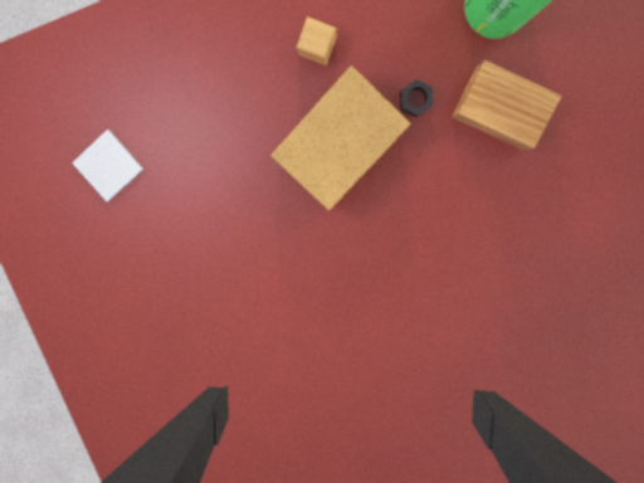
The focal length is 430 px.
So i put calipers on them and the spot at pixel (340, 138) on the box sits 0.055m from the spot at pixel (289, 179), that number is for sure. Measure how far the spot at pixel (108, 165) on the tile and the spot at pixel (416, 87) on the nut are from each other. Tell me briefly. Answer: Straight line: 0.216m.
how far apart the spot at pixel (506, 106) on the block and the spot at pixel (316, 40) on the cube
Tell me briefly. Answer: 0.125m
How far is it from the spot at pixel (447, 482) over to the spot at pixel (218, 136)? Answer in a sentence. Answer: I get 0.307m.
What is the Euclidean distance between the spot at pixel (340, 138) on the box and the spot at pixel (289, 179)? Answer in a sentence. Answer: It comes to 0.055m.
